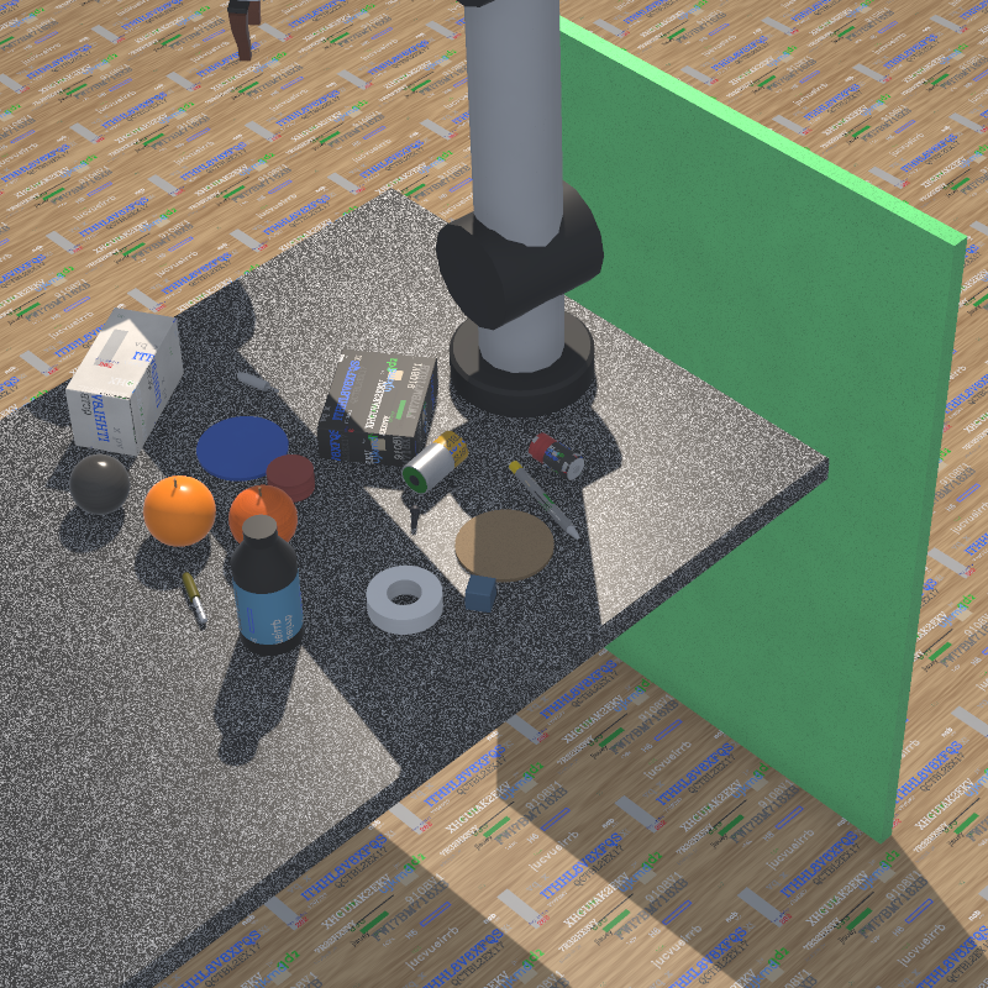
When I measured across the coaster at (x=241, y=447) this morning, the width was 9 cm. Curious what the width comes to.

9 cm

